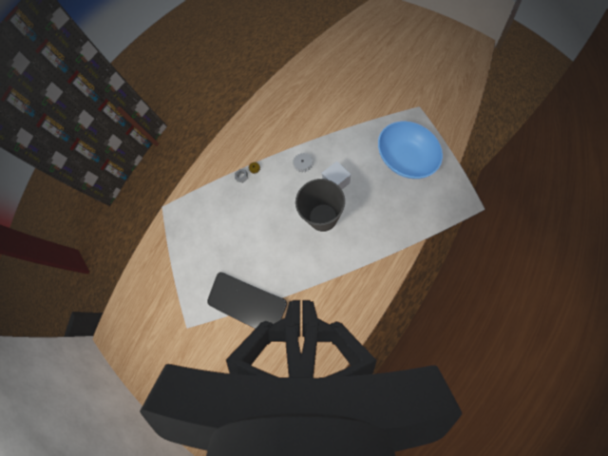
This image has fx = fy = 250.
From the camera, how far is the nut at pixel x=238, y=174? approximately 51.1 centimeters
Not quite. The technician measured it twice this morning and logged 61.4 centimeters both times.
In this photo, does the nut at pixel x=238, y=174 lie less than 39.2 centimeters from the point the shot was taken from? no
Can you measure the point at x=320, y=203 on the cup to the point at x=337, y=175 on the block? approximately 7.5 centimeters
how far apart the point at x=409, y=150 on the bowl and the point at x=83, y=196 approximately 322.8 centimeters
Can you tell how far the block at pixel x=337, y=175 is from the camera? approximately 53.4 centimeters
